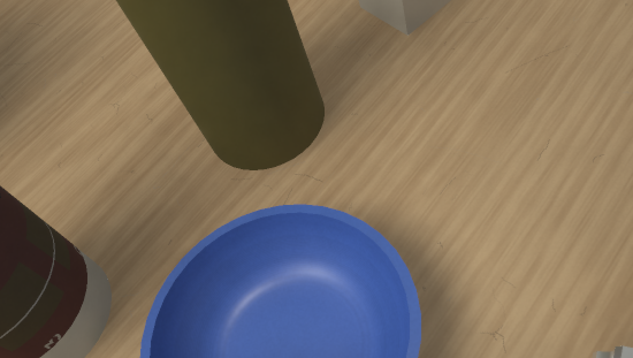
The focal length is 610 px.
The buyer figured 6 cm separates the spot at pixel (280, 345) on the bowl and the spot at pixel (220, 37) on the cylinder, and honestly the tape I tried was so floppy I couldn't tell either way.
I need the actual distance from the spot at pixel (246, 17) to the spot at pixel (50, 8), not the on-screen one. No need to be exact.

19 cm

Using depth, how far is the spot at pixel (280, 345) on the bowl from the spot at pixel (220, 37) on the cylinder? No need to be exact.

9 cm

